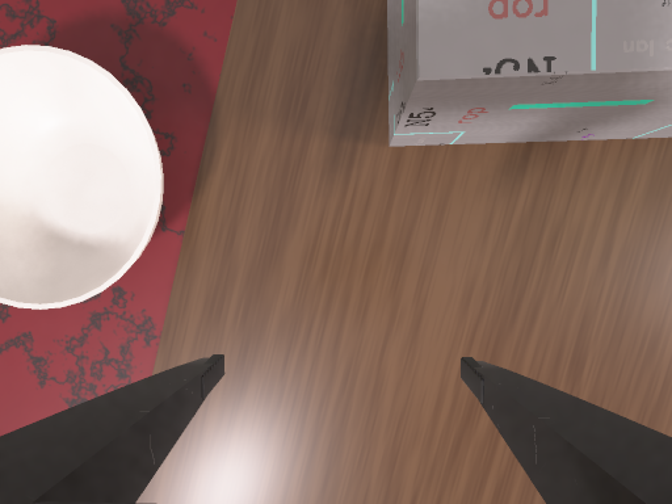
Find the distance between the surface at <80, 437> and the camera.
2.9 in

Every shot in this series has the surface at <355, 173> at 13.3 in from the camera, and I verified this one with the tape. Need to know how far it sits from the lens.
13.3 in

